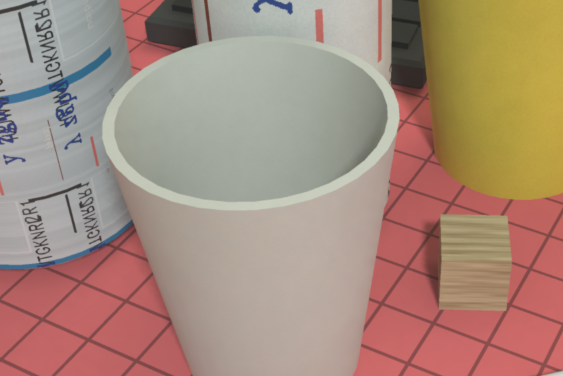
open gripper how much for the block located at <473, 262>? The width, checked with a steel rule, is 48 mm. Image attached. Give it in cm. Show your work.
Physical size = 4.8 cm (your figure)
So the width is 4.8 cm.
